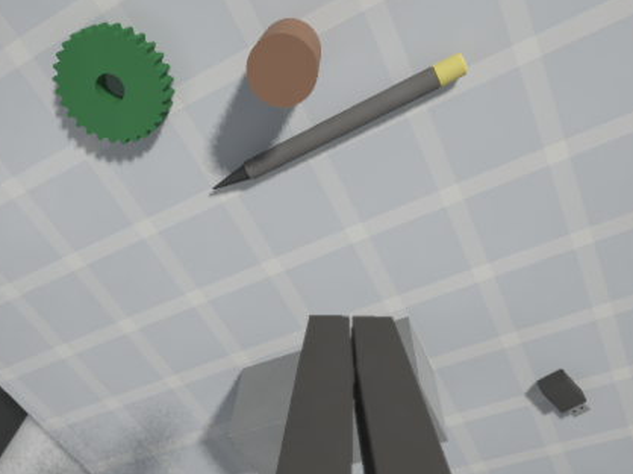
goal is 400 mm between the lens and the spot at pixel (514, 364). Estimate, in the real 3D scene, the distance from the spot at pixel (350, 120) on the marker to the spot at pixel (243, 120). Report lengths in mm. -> 57 mm
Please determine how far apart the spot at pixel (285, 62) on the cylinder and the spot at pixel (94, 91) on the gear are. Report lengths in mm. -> Roughly 105 mm in a straight line.
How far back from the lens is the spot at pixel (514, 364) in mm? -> Somewhere near 355 mm.
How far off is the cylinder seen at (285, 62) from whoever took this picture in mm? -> It's about 222 mm away.
